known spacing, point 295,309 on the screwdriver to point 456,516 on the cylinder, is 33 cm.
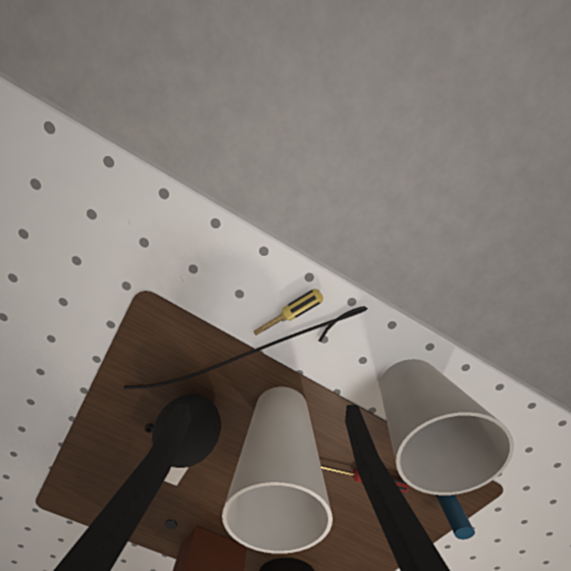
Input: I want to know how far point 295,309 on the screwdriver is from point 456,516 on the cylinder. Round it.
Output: 33 cm.
